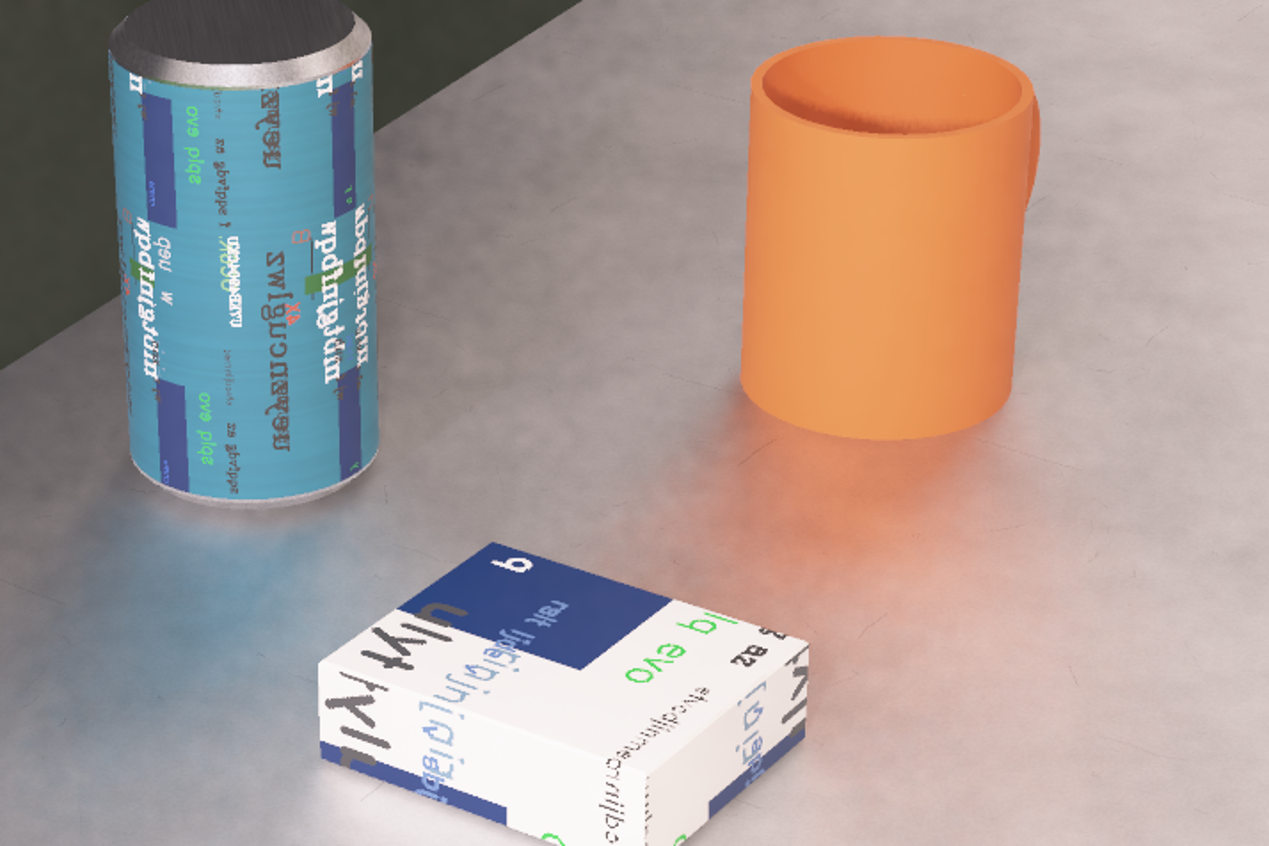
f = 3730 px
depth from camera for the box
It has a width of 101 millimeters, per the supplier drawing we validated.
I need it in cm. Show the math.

True size ≈ 10.1 cm (from the question)
Endpoints: (352, 639), (764, 771)
Size in the image = √((764 - 352)² + (771 - 639)²) = 433 px
Distance from the camera = focal length · true size / size in the image = 3730 · 10.1 / 433 = 87.0 cm
